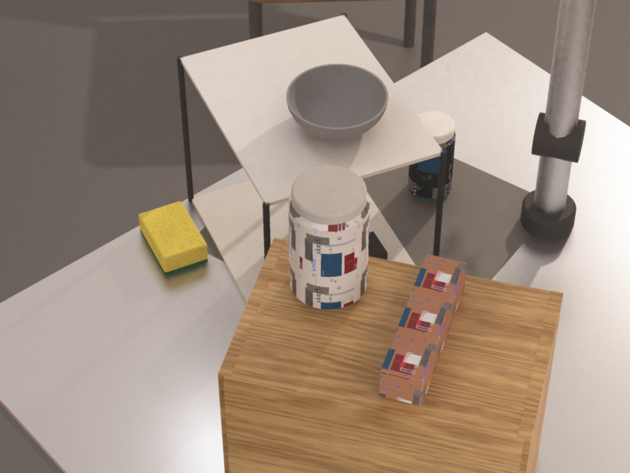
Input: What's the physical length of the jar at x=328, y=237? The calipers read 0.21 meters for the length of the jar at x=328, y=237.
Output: 0.21 meters
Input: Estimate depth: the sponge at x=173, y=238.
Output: approximately 2.87 meters
